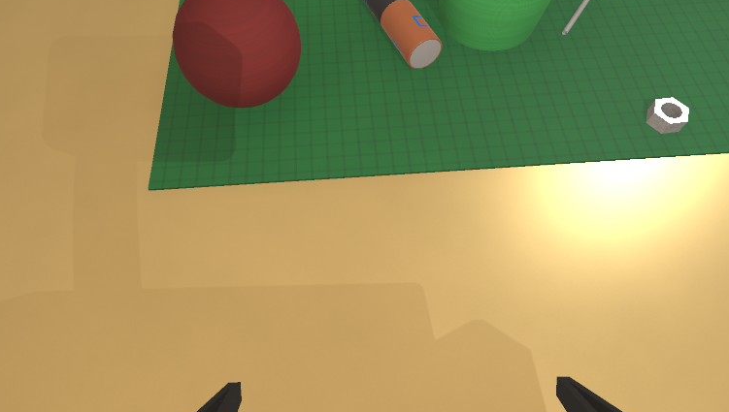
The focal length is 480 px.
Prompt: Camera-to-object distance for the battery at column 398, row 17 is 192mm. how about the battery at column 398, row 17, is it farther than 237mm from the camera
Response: No

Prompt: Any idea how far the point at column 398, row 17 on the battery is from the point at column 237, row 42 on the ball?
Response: ~71mm

